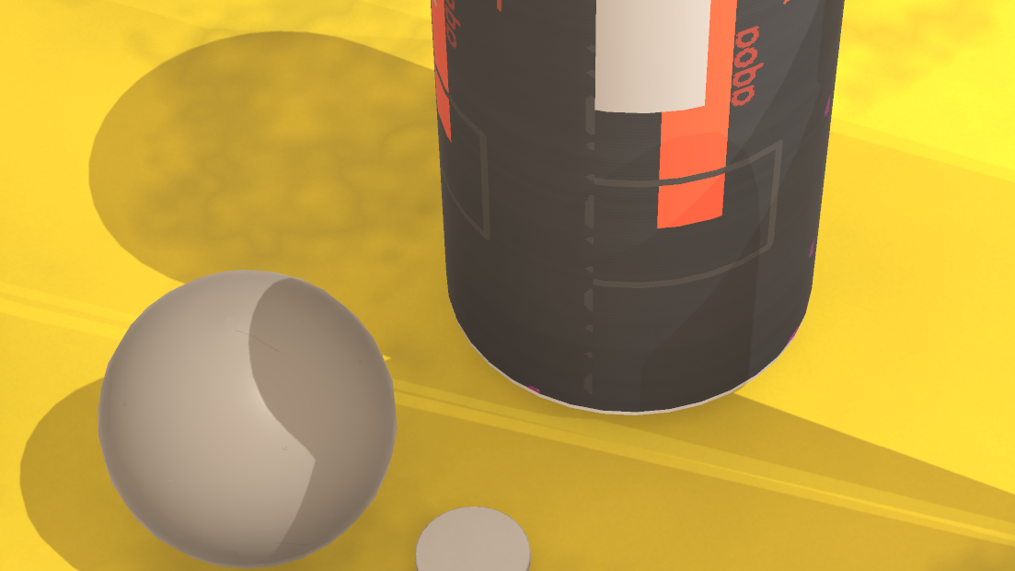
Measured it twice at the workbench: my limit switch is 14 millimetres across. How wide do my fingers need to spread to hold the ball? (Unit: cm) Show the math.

Depth ≈ 40.7 cm
Endpoints: (98, 433), (394, 404)
Apparent size = √((394 - 98)² + (433 - 404)²) = 297 px
Focal length ≈ 2530 px
Real size = depth · apparent size / focal length = 40.7 · 297 / 2530 = 4.8 cm
